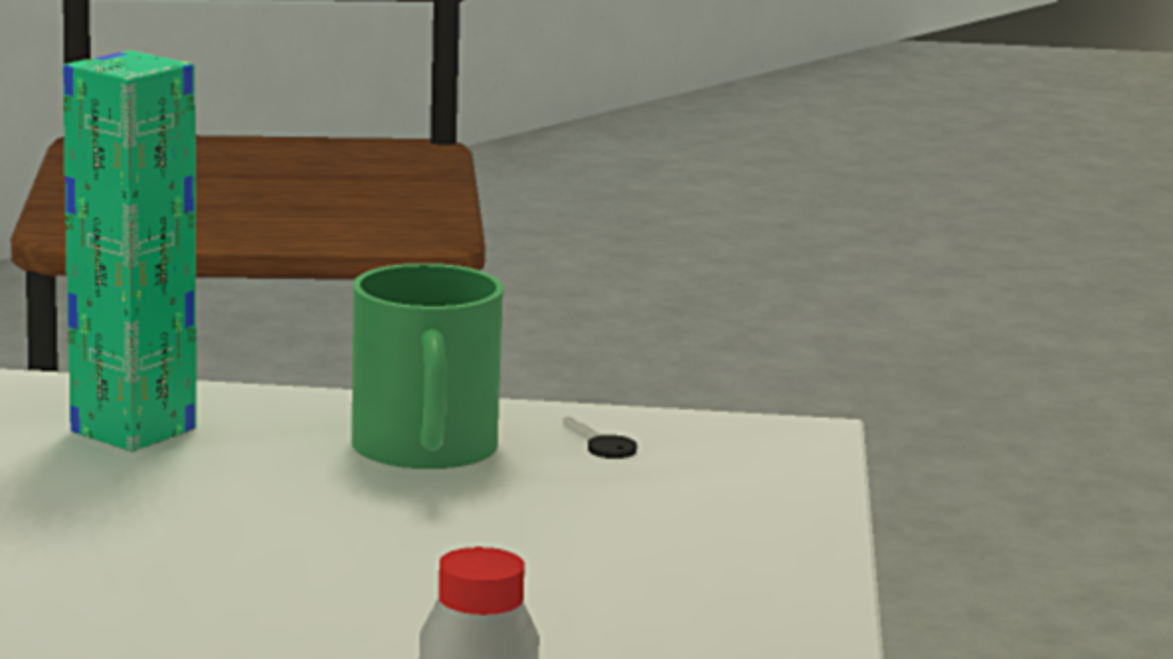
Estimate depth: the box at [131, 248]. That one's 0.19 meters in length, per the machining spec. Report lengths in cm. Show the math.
Actual size ≈ 19.0 cm, as given
Edge pixels: (129, 50), (129, 450)
Apparent size = 450 - 50 = 400 px
Focal length ≈ 2880 px
Depth = focal length * actual size / apparent size = 2880 * 19.0 / 400 = 136.8 cm
